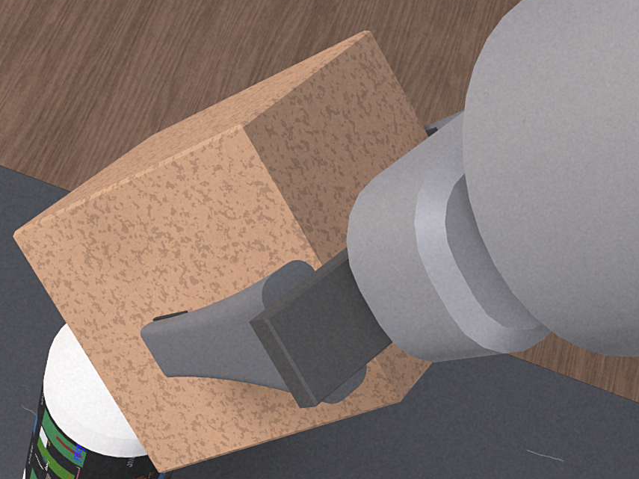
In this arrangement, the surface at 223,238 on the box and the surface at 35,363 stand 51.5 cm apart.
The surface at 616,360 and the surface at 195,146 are 199.5 cm apart.
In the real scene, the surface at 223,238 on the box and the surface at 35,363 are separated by 51.5 cm, point to point.
